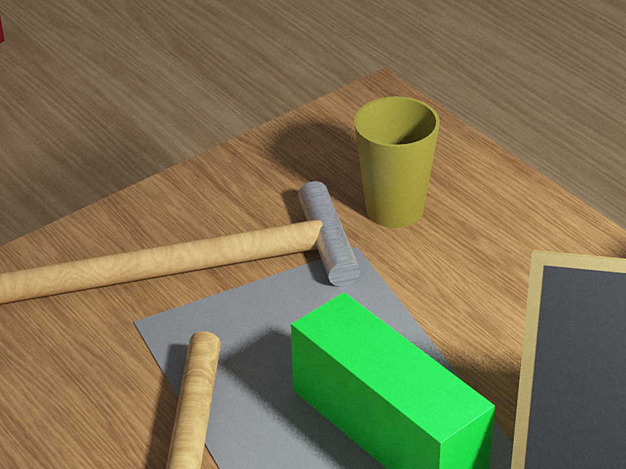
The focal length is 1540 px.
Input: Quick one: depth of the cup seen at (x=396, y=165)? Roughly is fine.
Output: I'd estimate 50 inches.
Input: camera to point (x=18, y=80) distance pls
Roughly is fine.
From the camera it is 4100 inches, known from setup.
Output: That 4100 inches doesn't fit this picture. I'd estimate 105 inches.
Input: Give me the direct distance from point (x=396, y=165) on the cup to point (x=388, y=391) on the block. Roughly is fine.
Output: About 10 inches, straight-line.
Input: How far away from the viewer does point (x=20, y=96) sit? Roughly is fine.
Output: 103 inches or so.
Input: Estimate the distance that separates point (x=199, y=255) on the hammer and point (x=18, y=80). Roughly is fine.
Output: roughly 58 inches
